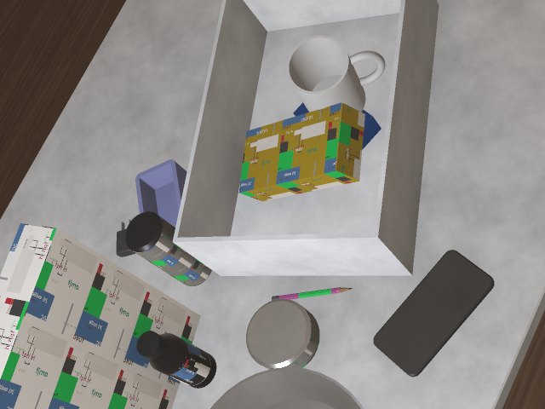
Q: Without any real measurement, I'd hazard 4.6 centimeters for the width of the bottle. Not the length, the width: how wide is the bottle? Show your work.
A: Distance from the camera ≈ 105.2 cm
Edge pixels: (167, 375), (184, 341)
Size in the image = √((184 − 167)² + (375 − 341)²) = 38 px
Focal length ≈ 900 px
Actual size = distance from the camera × size in the image ÷ focal length = 105.2 × 38 ÷ 900 = 4.4 cm
